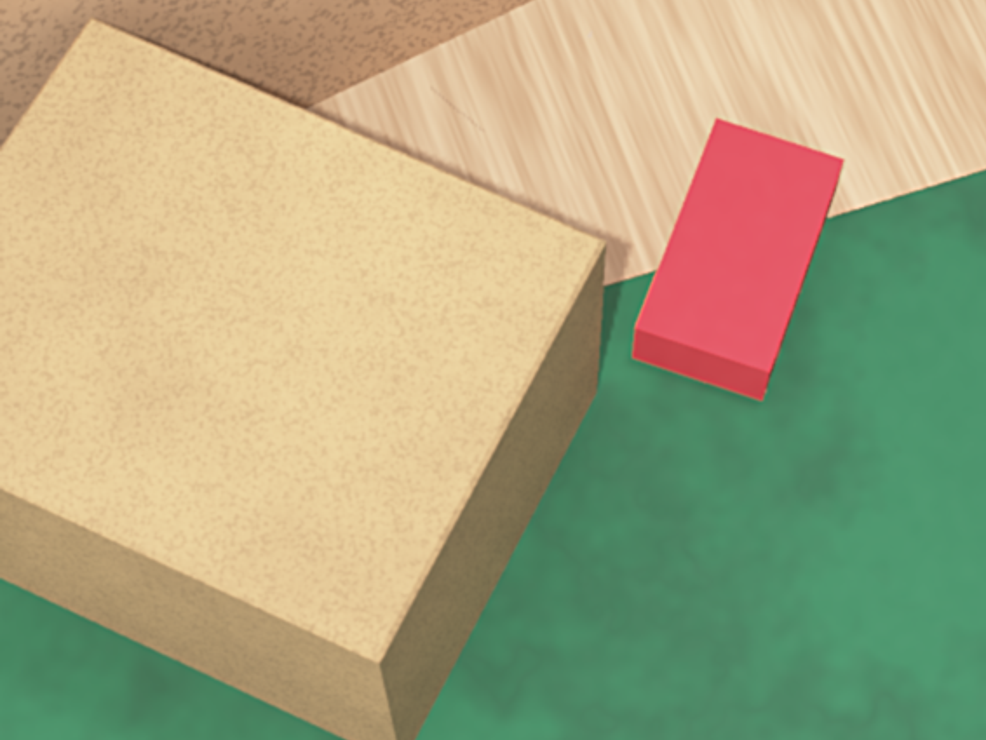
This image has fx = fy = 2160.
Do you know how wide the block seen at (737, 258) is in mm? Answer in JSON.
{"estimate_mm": 26}
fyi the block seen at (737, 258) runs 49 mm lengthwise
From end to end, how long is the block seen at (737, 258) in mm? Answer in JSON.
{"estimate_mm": 49}
